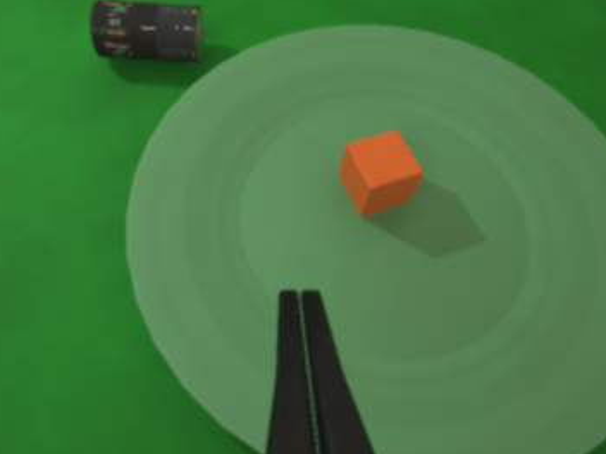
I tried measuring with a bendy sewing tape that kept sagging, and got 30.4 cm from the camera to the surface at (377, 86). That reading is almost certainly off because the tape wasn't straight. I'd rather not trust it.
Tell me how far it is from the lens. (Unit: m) 0.288m.
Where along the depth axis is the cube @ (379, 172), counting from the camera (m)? 0.231m.
